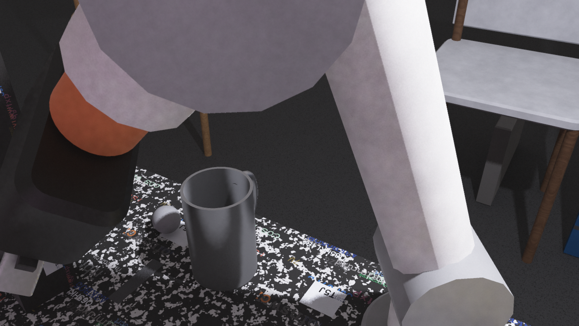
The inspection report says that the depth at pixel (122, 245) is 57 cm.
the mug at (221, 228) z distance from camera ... 46.8 cm
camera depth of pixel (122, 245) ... 57 cm
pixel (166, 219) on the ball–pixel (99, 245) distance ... 8.3 cm
